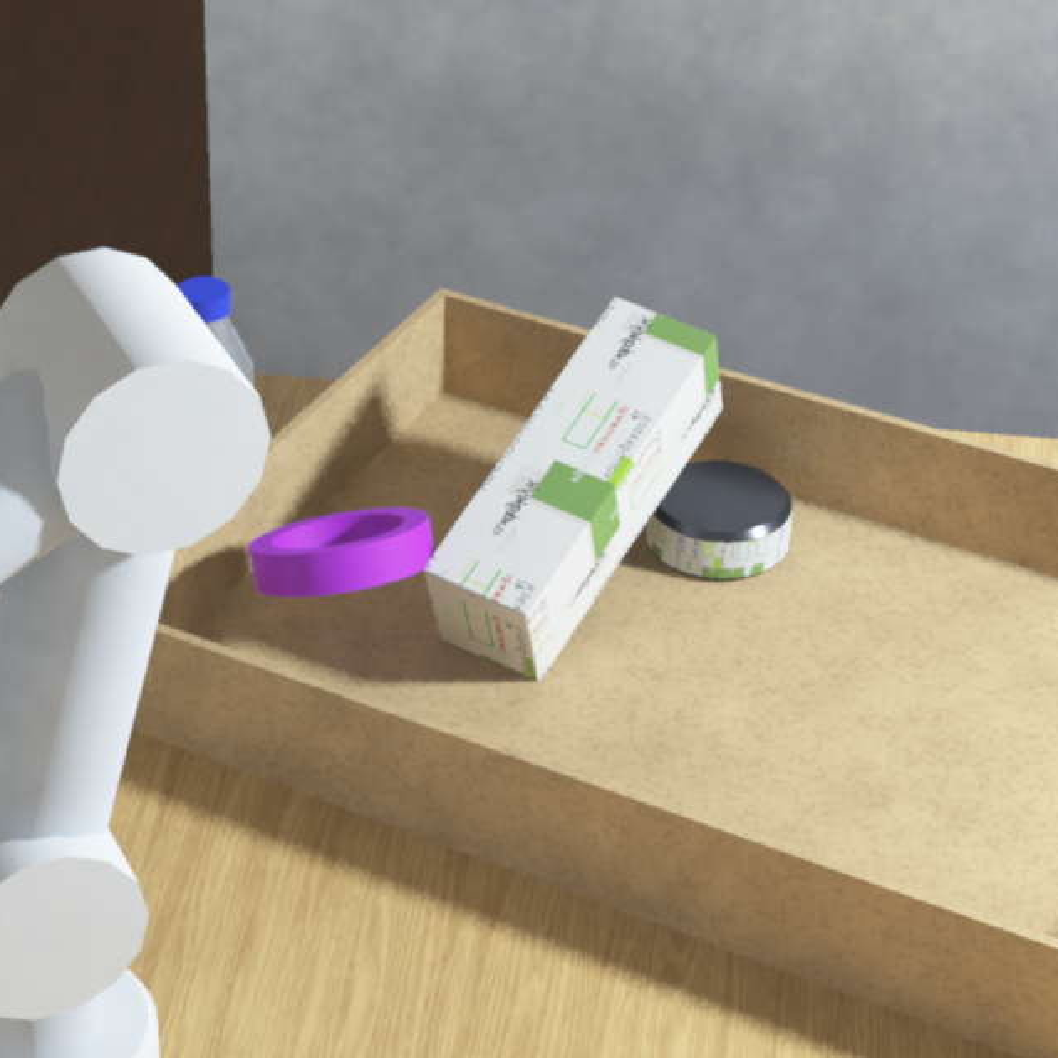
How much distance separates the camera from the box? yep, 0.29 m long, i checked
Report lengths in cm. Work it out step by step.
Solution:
Real span ≈ 29.0 cm (your figure)
Opposite edges: (466, 647), (683, 324)
Span in the image = sqrt((683 - 466)^2 + (647 - 324)^2) = 389 px
Focal length ≈ 3110 px
Distance from the camera = focal length * real span / span in the image = 3110 * 29.0 / 389 = 231.9 cm
